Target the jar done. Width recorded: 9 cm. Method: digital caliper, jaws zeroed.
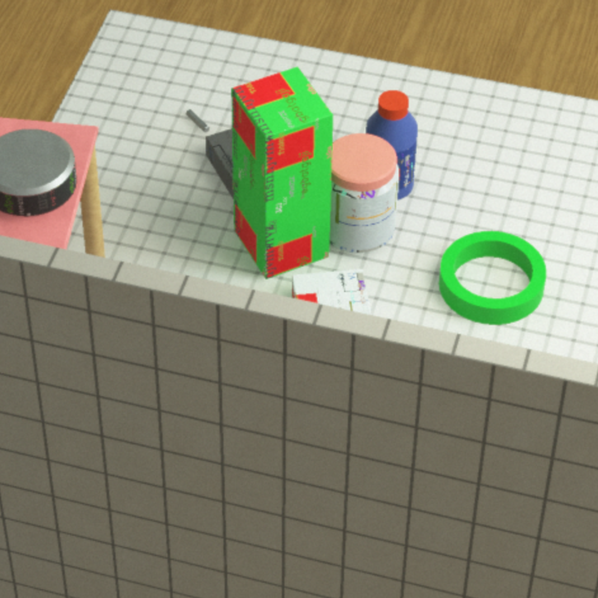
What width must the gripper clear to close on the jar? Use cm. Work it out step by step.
True span = 9.0 cm (given)
So the width is 9.0 cm.
